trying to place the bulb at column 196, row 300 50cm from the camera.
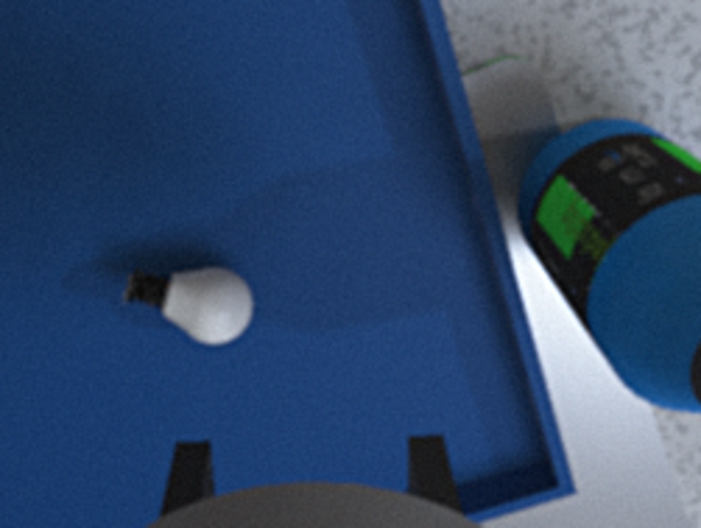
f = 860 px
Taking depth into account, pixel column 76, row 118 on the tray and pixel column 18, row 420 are 10.4cm apart.
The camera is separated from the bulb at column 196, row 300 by 23.9cm.
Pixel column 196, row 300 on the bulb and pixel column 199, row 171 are 3.7cm apart.
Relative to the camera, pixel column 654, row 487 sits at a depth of 31.2cm.
